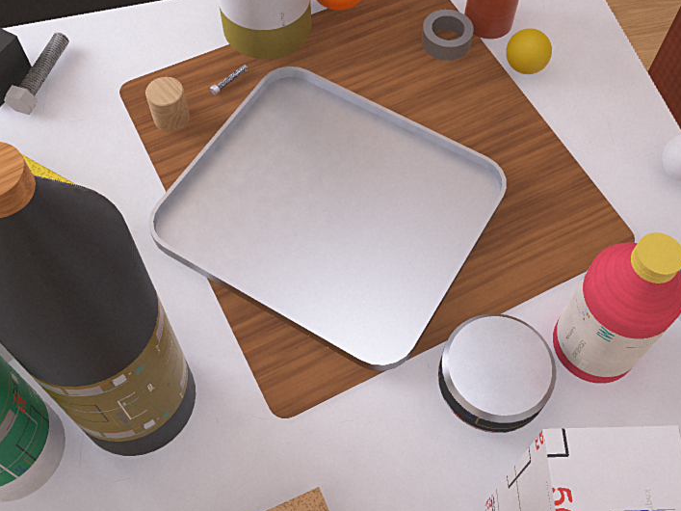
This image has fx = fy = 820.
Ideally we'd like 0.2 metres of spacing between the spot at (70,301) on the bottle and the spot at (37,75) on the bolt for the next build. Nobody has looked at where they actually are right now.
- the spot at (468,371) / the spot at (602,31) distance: 0.41 metres
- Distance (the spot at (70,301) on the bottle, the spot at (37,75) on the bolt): 0.43 metres
